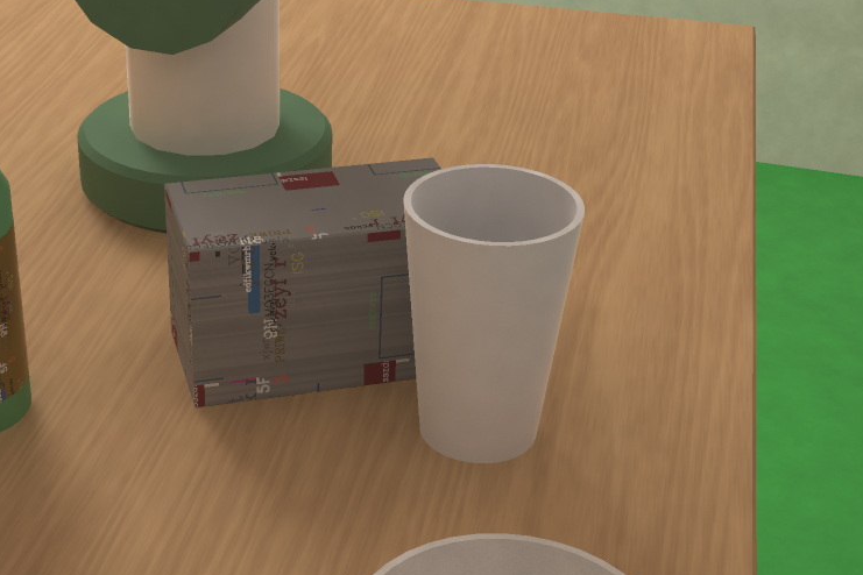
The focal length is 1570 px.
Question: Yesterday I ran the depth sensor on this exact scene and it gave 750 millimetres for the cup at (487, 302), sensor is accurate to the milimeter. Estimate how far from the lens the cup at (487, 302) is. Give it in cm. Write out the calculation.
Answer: Depth ~ 75.0 cm (given)
No estimate is needed, so the answer is 75.0 cm.
